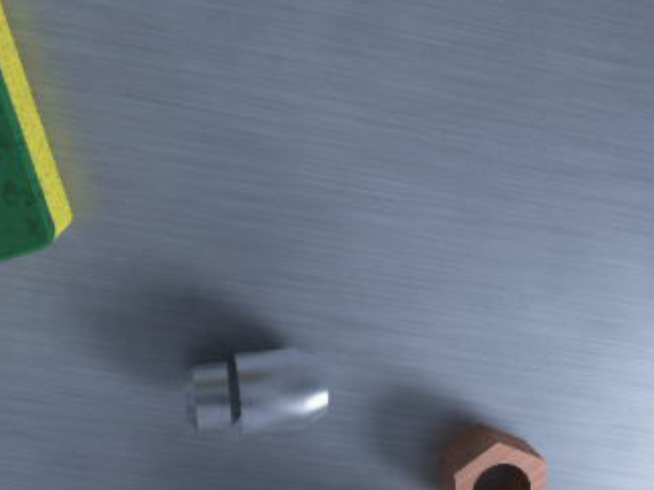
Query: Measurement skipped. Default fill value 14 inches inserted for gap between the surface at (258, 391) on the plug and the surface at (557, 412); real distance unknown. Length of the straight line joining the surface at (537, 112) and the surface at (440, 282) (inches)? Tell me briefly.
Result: Straight line: 2.1 inches.
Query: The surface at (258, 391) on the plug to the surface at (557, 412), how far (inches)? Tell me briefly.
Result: My estimate is 3.7 inches.
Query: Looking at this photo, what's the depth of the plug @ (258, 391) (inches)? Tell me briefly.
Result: The plug @ (258, 391) sits about 7.8 inches away.
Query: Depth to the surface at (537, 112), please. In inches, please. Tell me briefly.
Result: Its depth is about 8.7 inches.
